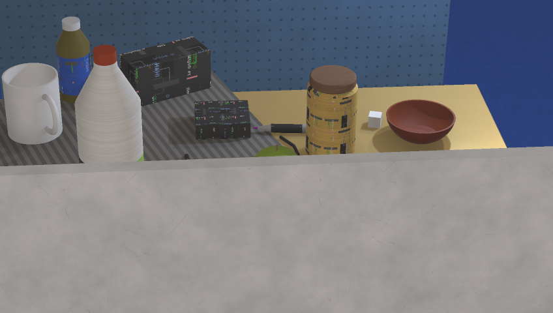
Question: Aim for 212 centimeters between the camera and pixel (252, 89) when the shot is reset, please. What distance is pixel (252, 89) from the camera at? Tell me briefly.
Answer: I'd estimate 255 centimeters.

